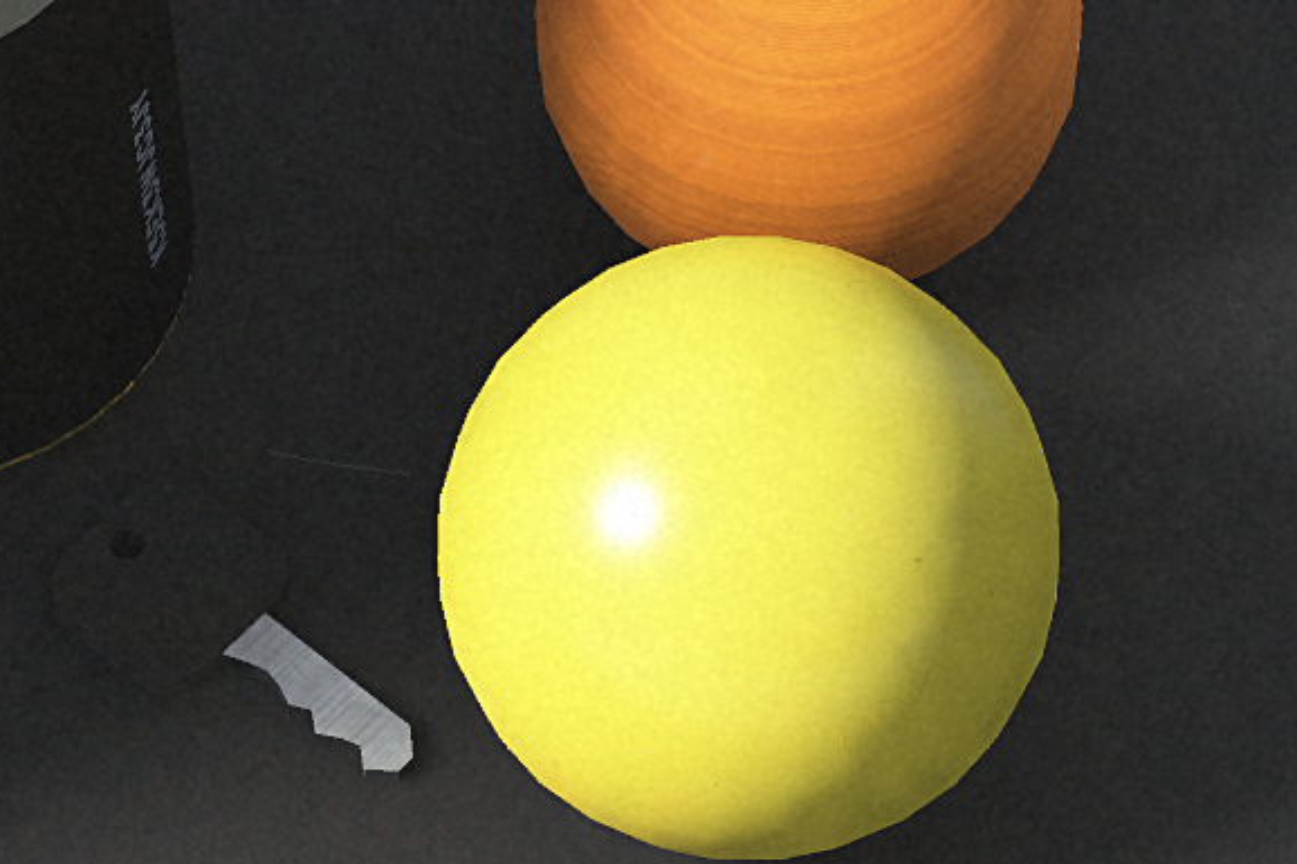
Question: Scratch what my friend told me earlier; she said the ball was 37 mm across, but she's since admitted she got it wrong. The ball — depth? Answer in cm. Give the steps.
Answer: True size ≈ 6.5 cm
Edges: (438, 547), (1058, 547)
Size in the image = 1058 - 438 = 620 px
Focal length ≈ 6910 px
Depth = focal length · true size / size in the image = 6910 · 6.5 / 620 = 72.4 cm
